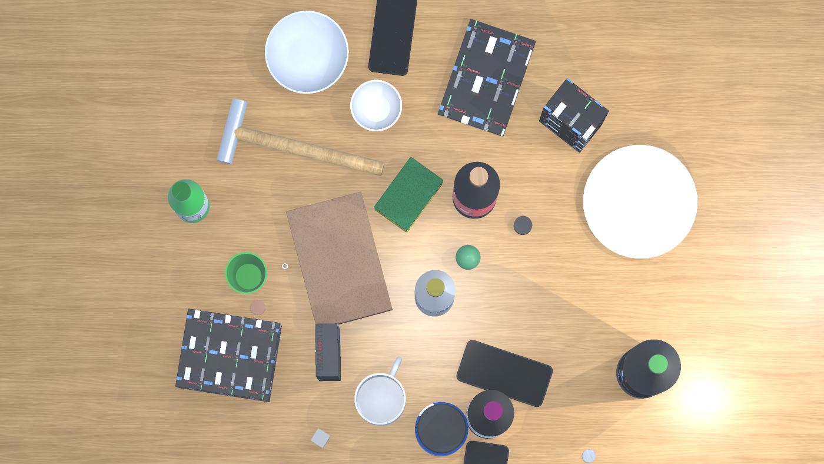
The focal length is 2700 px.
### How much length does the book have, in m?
It comes to about 0.18 m.

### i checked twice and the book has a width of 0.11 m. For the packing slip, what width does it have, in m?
Using the given value, 0.11 m.

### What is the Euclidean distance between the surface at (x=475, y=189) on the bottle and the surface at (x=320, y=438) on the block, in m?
Straight line: 0.48 m.

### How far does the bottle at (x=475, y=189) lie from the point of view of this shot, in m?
It's 4.04 m away.

